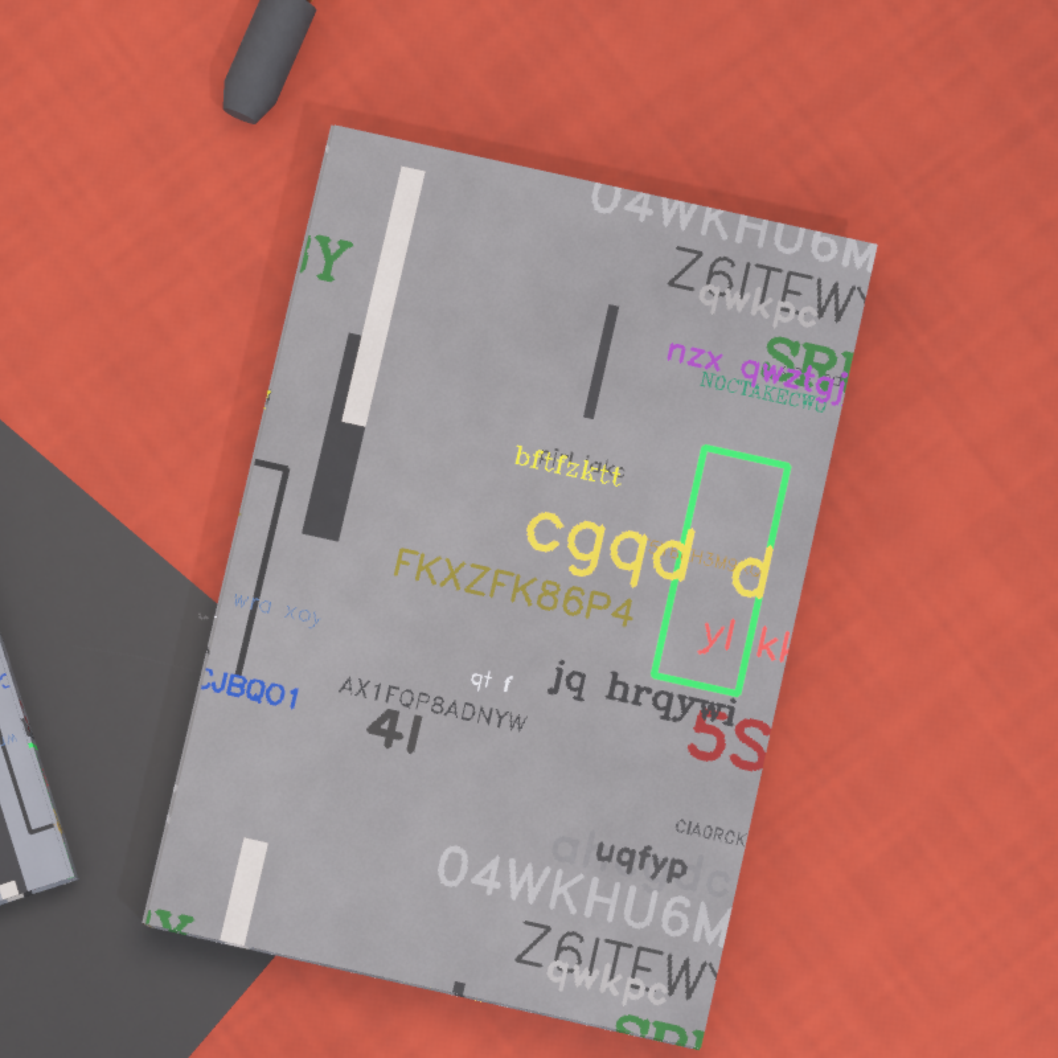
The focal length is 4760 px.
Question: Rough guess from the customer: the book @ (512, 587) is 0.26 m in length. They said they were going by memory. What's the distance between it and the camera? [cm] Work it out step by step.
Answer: Real size ≈ 21.3 cm
Edges: (421, 987), (599, 184)
Apparent size = √((599 − 421)² + (987 − 184)²) = 822 px
Depth = focal length × real size ÷ apparent size = 4760 × 21.3 ÷ 822 = 123.3 cm
